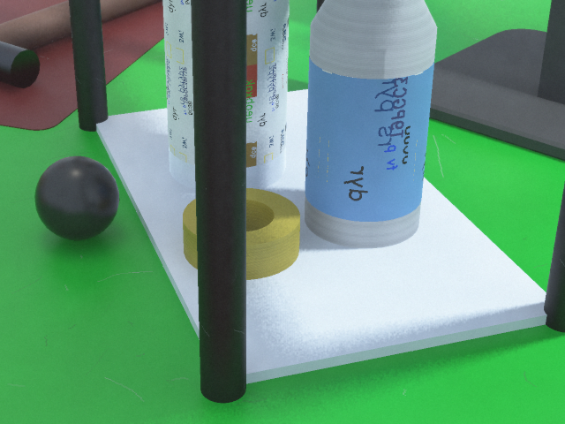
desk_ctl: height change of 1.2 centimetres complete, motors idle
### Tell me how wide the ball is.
Around 4.2 centimetres.

